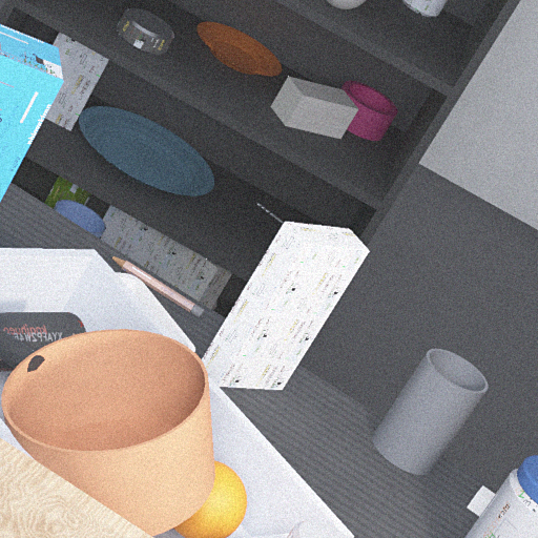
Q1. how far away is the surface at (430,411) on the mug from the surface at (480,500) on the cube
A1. 0.3 ft

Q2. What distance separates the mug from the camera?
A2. 7.7 ft

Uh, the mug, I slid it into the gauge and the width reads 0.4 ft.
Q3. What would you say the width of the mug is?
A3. 0.4 ft

